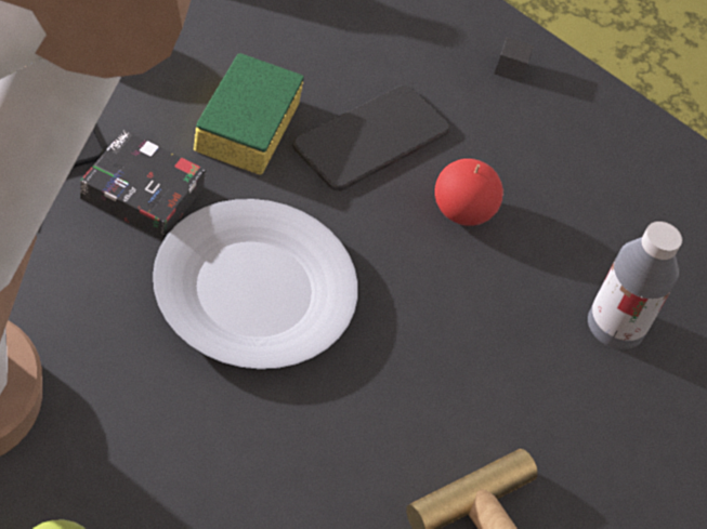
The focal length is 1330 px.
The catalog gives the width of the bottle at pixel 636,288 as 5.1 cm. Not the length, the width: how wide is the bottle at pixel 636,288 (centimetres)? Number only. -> 5.1
